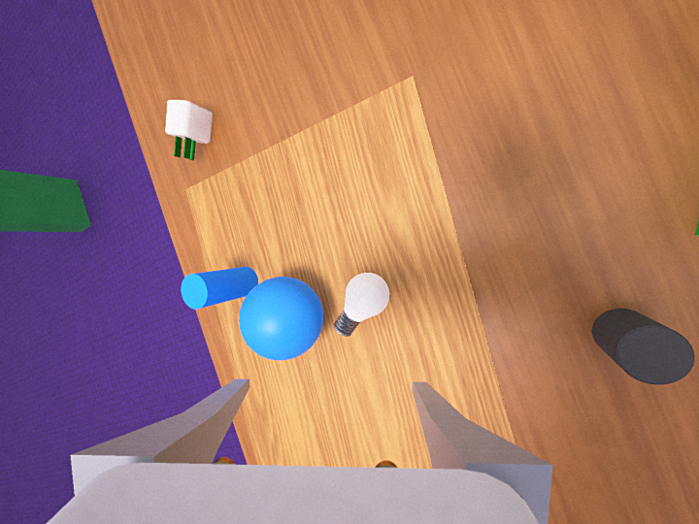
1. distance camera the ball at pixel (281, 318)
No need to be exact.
22 centimetres
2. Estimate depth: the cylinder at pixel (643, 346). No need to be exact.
16 centimetres
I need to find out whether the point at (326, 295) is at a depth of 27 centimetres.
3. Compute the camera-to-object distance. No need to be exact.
28 centimetres
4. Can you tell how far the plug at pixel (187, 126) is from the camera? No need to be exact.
29 centimetres
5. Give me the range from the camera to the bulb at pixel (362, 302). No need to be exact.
23 centimetres
